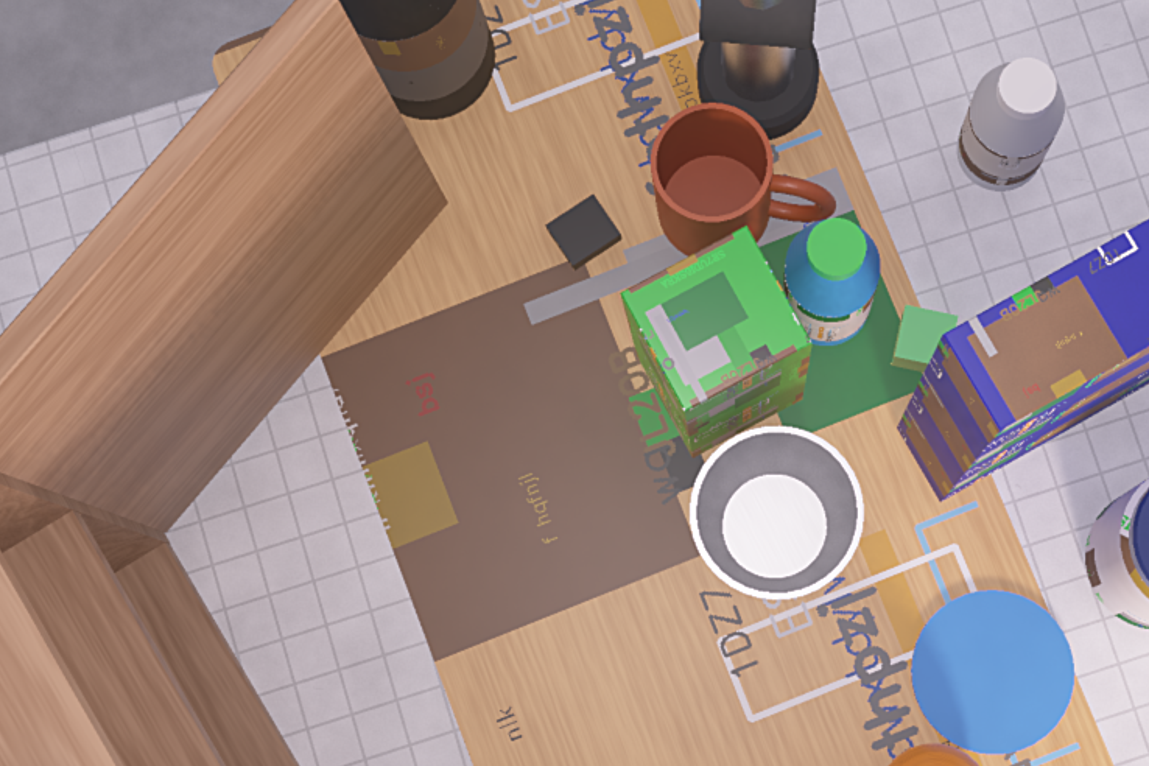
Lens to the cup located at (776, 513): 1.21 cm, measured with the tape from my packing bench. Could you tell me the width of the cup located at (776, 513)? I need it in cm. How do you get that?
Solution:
1.21 cm can't be right, so I'll go by the picture.
Depth ≈ 120.8 cm
Endpoints: (690, 513), (863, 513)
Size in the image = 863 - 690 = 173 px
Focal length ≈ 2260 px
Real size = depth * size in the image / focal length = 120.8 * 173 / 2260 = 9.2 cm
